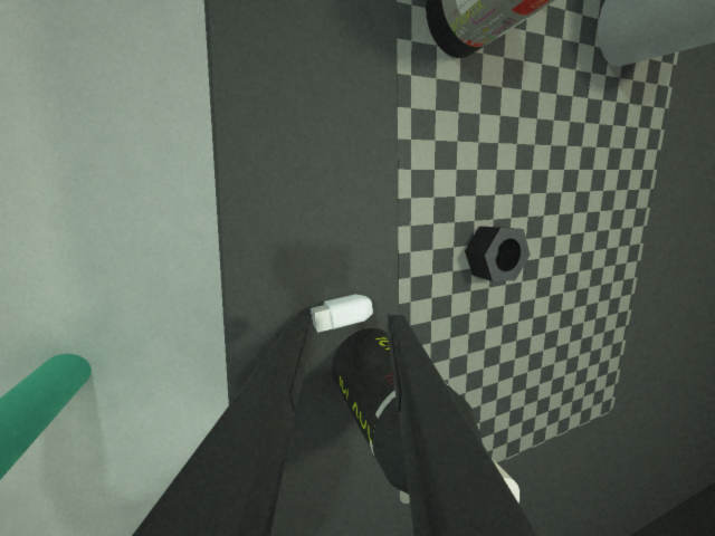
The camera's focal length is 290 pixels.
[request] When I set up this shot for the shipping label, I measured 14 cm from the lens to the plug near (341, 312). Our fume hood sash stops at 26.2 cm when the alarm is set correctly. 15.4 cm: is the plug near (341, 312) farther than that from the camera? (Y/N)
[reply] N
